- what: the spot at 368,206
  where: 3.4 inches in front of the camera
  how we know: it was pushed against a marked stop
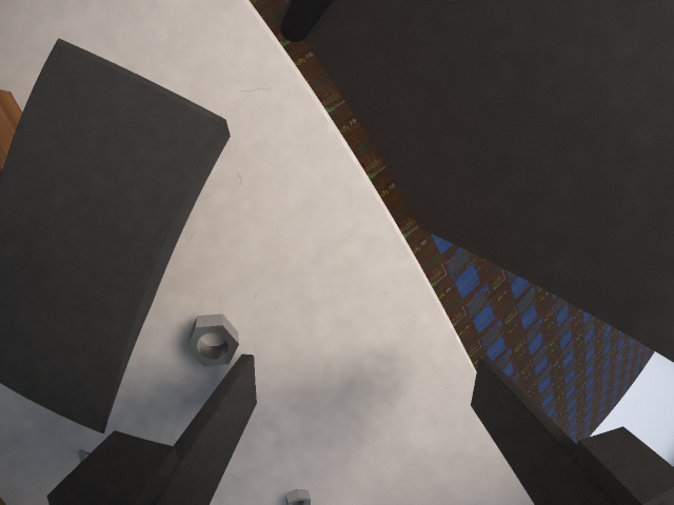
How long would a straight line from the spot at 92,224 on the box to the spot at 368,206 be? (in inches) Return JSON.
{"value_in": 2.7}
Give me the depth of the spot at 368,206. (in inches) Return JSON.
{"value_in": 3.4}
